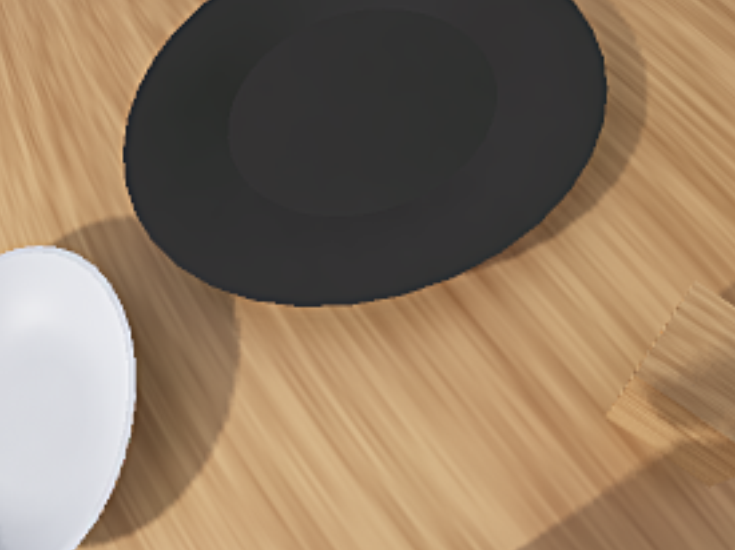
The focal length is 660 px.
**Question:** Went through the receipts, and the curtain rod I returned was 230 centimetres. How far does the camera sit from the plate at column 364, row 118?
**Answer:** 29 centimetres

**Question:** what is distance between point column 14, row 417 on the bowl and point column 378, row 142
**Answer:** 19.9 centimetres

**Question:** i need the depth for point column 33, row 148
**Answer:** 33.5 centimetres

